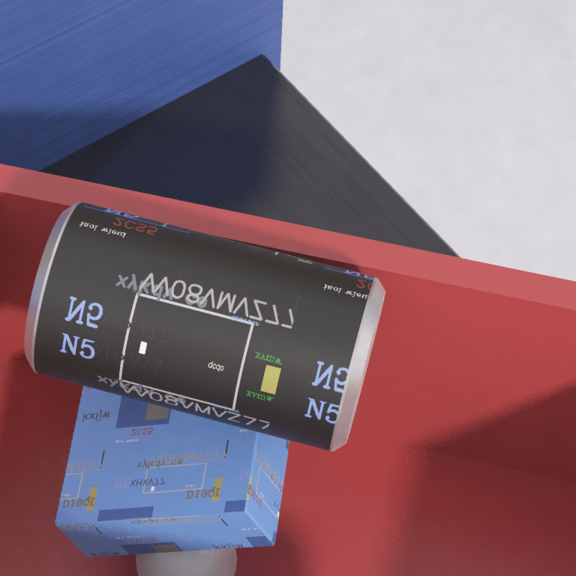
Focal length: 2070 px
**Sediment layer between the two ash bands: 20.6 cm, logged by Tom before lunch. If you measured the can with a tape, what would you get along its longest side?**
Around 12.2 cm, longest side.

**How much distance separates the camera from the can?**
Roughly 73.4 cm from the viewpoint.

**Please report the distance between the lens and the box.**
I'd say 78.3 cm.

